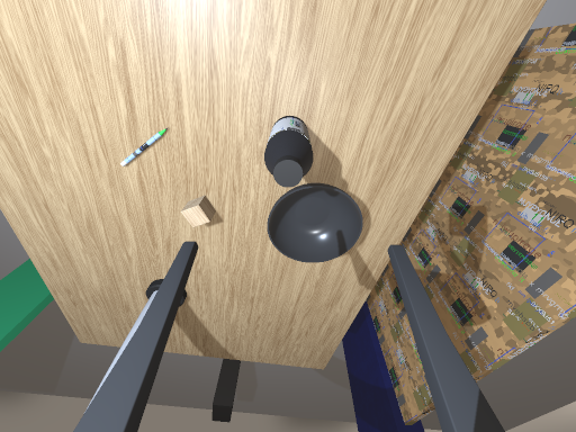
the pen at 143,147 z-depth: 14.3 inches
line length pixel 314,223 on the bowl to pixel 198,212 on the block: 8.3 inches
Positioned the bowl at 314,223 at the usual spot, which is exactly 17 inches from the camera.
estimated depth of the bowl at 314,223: 17 inches
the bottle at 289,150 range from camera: 9.3 inches
